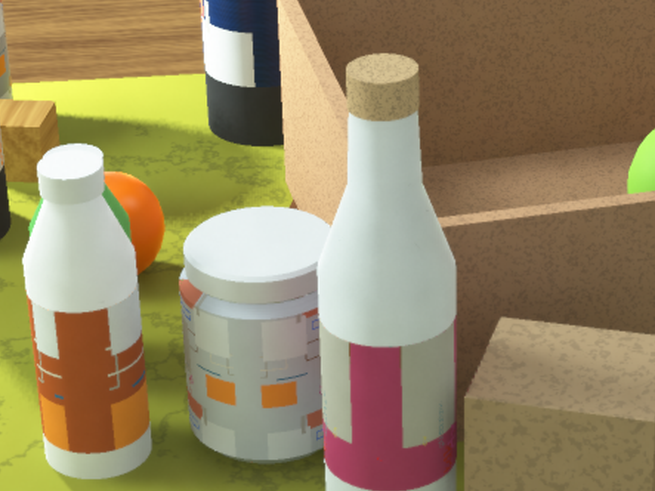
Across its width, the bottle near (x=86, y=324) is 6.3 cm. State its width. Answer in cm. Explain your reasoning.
Actual size = 6.3 cm (as stated)
So the width is 6.3 cm.
